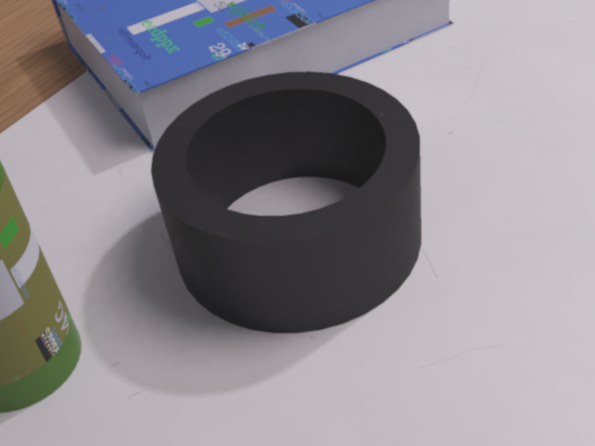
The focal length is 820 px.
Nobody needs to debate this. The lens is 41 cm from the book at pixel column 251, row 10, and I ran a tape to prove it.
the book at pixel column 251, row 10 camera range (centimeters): 41
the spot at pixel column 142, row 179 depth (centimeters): 37.6
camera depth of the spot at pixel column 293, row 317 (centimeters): 29.5
